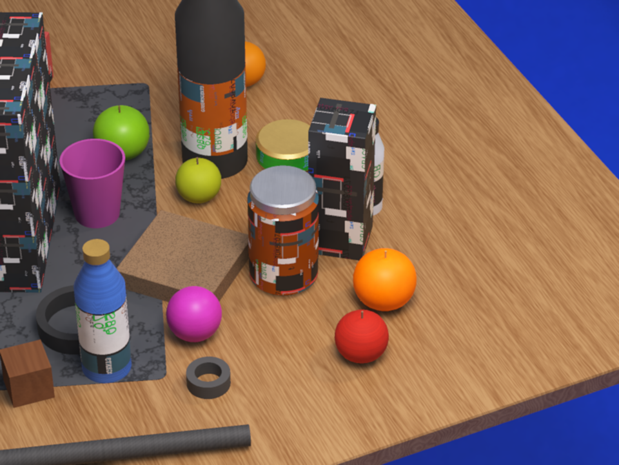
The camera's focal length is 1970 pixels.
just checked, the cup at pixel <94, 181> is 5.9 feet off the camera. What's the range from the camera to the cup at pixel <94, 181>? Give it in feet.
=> 5.9
